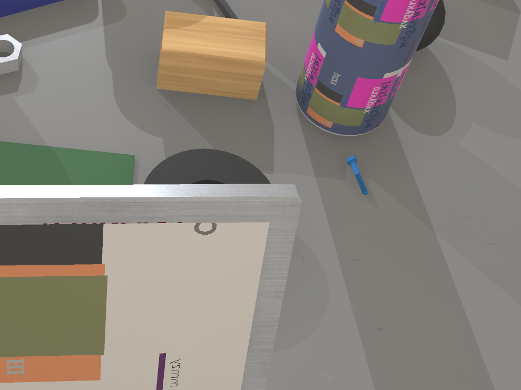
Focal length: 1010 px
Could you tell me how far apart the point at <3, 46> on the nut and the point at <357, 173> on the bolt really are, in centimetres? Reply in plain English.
I'd say 21 cm.

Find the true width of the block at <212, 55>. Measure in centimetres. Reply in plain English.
roughly 5.8 cm

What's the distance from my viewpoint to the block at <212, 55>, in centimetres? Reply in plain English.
Looks like 54.2 cm.

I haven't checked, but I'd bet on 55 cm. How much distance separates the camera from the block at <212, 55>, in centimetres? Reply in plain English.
Depth: 54.2 cm.

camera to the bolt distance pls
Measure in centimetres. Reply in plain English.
It's roughly 54.3 cm from the lens.

